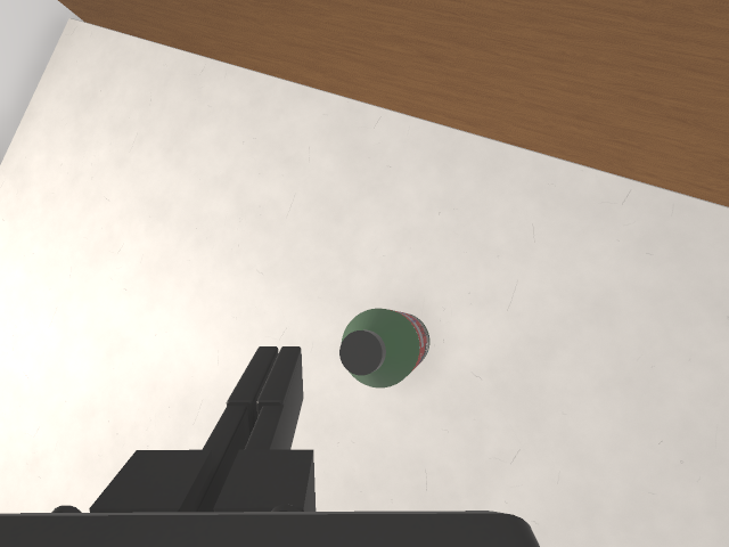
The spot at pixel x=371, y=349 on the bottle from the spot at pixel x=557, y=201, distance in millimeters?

Roughly 292 mm.

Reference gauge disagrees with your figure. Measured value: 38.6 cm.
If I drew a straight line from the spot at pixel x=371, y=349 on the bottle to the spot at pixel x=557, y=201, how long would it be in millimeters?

386 mm.

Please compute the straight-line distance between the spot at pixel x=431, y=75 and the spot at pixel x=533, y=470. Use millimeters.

Roughly 1704 mm.

